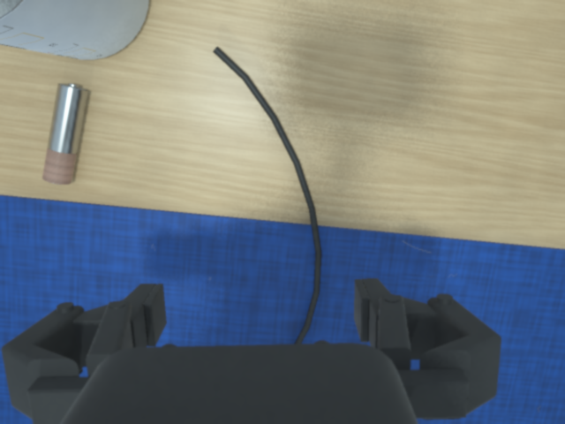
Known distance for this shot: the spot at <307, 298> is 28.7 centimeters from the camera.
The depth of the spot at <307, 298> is 28.7 centimeters.
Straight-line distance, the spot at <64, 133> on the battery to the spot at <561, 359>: 31 centimeters.
